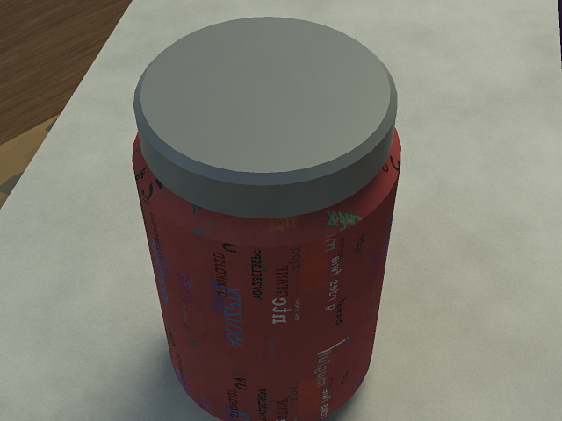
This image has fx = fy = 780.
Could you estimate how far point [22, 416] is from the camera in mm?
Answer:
around 264mm
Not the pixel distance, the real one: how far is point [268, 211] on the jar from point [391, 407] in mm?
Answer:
around 115mm
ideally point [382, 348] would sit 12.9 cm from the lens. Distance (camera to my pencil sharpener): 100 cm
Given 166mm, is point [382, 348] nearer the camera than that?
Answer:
nope
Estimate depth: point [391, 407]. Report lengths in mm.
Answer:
around 266mm
